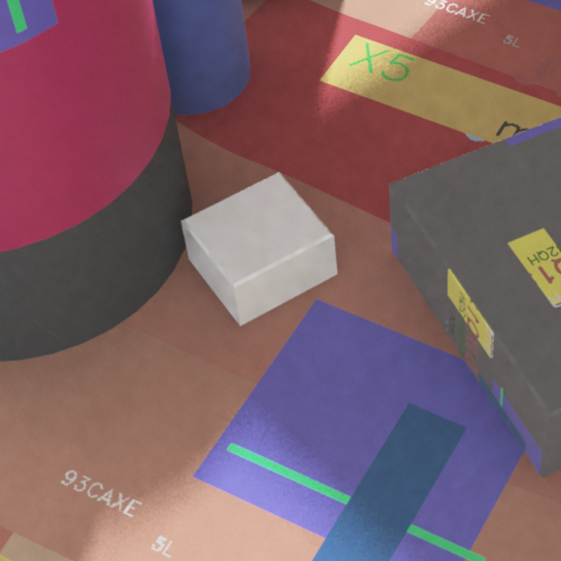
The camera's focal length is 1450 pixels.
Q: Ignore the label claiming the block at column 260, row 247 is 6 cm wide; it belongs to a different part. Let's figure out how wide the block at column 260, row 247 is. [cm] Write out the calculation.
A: Distance ≈ 35.5 cm
Endpoints: (203, 277), (316, 216)
Apparent size = √((316 − 203)² + (277 − 216)²) = 128 px
True size = distance × apparent size / focal length = 35.5 × 128 / 1450 = 3.1 cm
